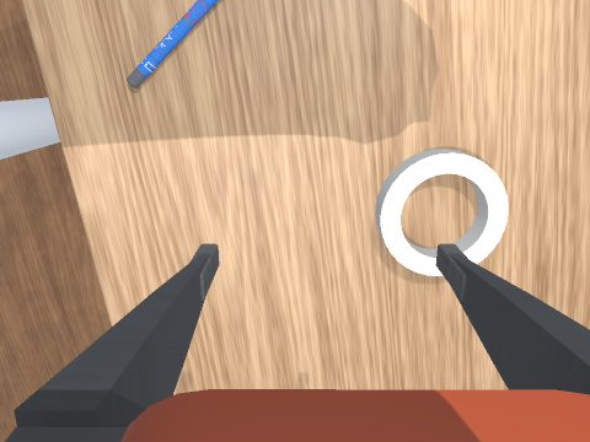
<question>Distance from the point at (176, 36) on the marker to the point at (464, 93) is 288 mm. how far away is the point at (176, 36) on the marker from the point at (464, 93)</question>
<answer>Straight line: 288 mm.</answer>
